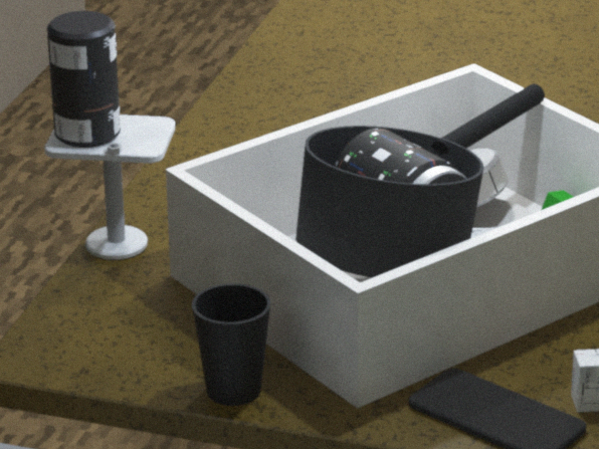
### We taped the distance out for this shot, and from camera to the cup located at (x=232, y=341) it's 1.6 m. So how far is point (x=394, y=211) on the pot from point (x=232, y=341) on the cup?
0.17 m

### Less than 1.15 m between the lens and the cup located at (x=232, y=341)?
no

